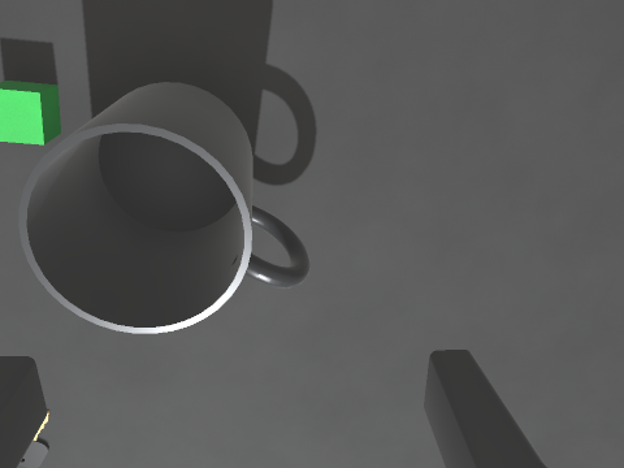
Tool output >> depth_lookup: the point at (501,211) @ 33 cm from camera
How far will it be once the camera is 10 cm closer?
23 cm.

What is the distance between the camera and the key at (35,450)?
Approx. 36.7 cm.

